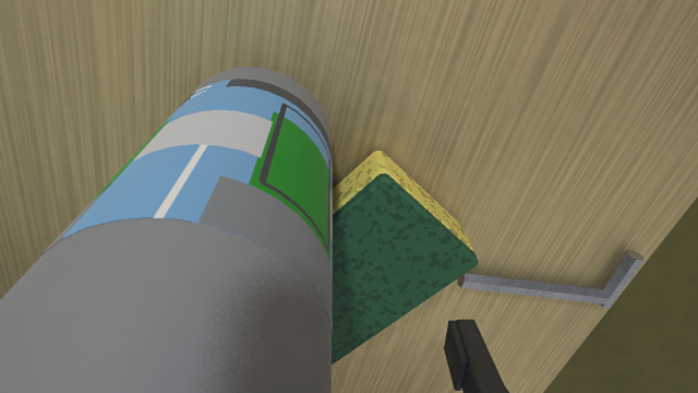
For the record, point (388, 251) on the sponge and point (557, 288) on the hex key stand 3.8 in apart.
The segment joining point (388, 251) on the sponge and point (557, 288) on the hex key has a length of 3.8 in.
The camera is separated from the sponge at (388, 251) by 6.1 in.
